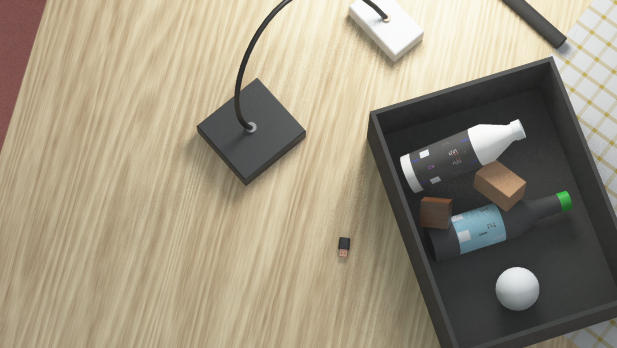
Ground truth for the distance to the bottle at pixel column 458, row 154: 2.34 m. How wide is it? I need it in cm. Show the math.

Distance = 234.0 cm, as given
Endpoints: (456, 133), (471, 170)
Size in pixels = √((471 - 456)² + (170 - 133)²) = 40 px
Focal length ≈ 1530 px
Real size = distance × size in pixels / focal length = 234.0 × 40 / 1530 = 6.1 cm
